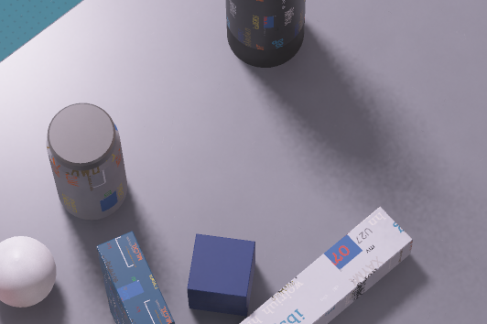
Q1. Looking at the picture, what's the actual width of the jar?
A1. It measures about 0.07 metres.

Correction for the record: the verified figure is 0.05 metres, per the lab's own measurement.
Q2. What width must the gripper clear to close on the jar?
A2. 0.05 metres wide.

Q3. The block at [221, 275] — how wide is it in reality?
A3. 0.04 metres wide.

